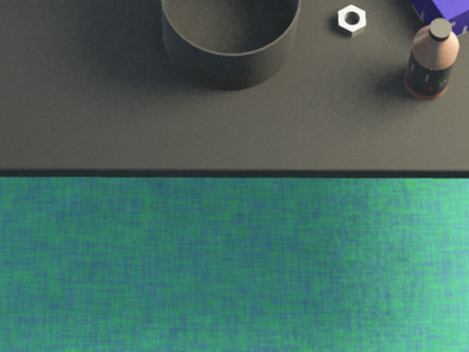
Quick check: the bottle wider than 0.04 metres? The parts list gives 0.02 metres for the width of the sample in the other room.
Yes.
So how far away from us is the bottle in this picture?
2.58 metres.
